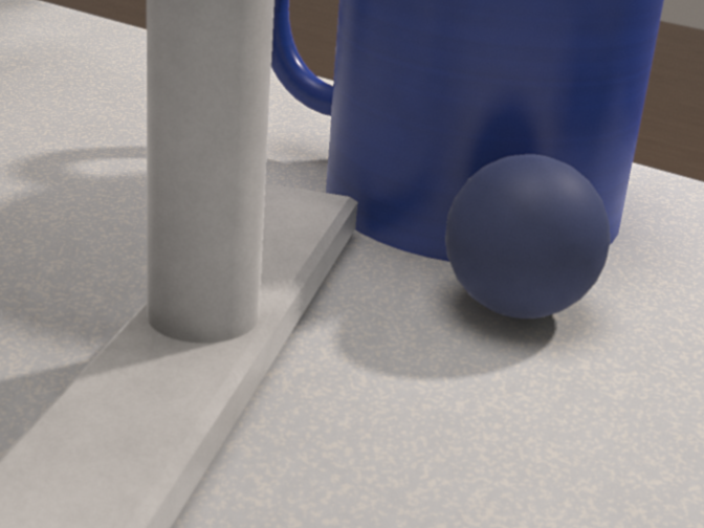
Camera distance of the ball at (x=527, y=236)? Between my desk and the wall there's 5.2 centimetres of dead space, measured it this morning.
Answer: About 24.5 centimetres.
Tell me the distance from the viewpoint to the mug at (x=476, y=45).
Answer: About 27 centimetres.
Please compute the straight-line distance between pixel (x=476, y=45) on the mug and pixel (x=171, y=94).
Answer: About 9.6 centimetres.
